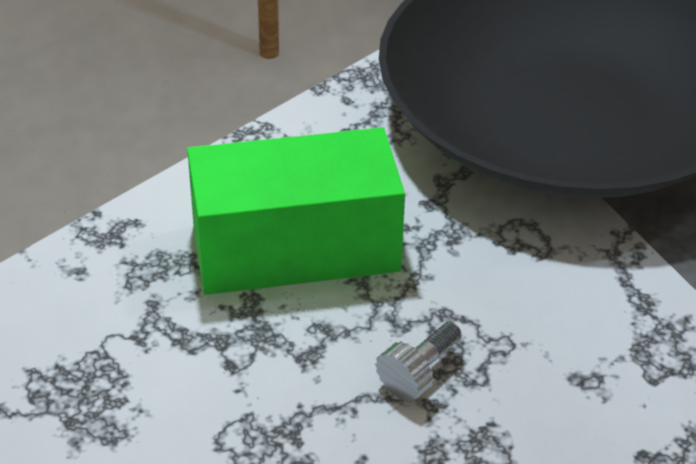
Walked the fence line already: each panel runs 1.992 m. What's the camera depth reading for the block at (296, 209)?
Around 0.497 m.
